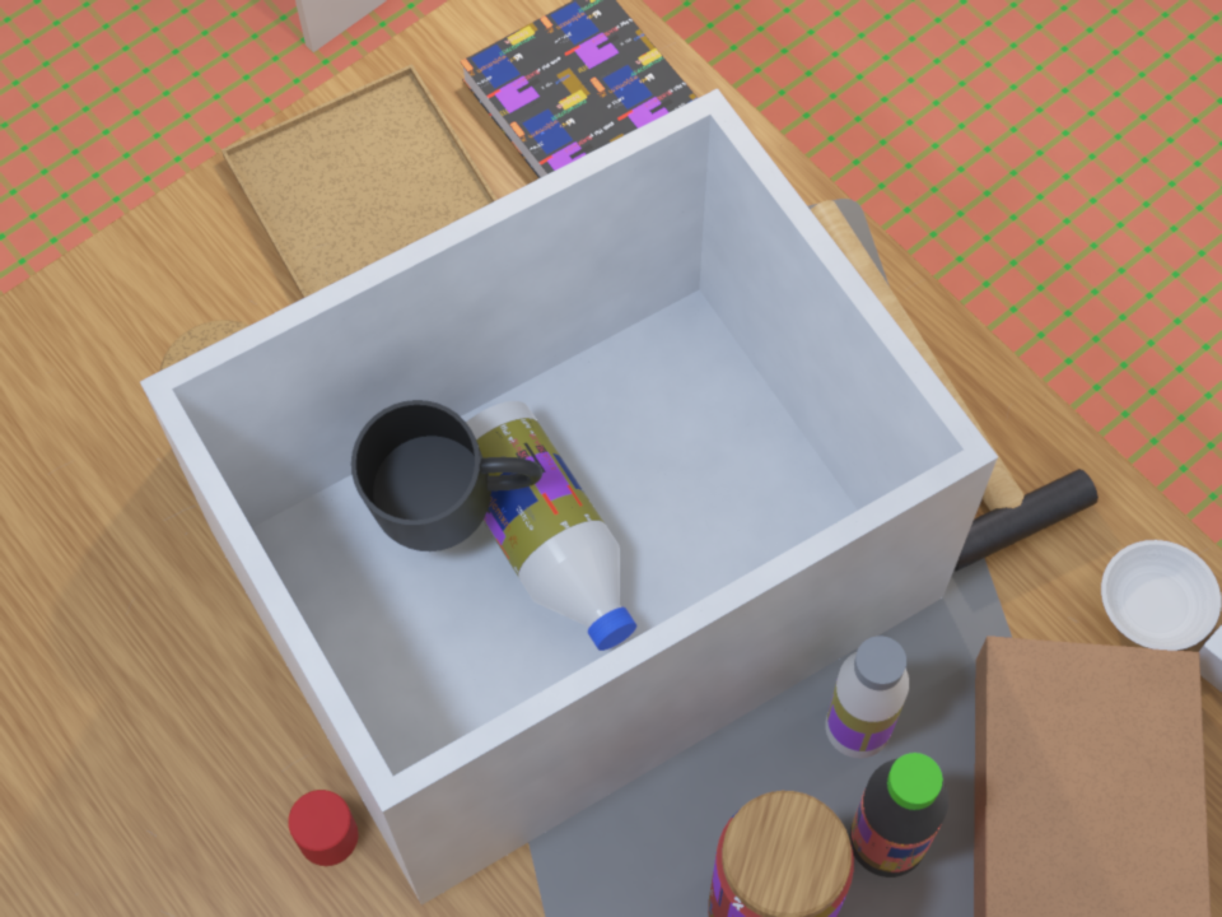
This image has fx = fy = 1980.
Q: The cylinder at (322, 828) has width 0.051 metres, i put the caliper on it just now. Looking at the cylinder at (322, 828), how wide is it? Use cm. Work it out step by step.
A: Real span = 5.1 cm (as stated)
So the width is 5.1 cm.
